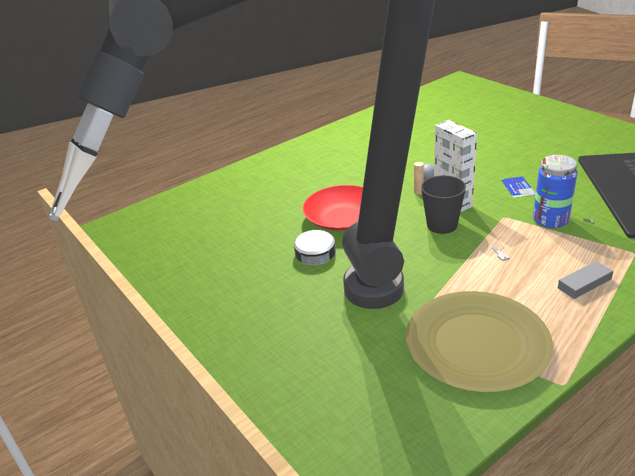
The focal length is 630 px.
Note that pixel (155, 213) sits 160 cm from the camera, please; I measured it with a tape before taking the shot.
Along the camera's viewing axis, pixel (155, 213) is 160 cm out.
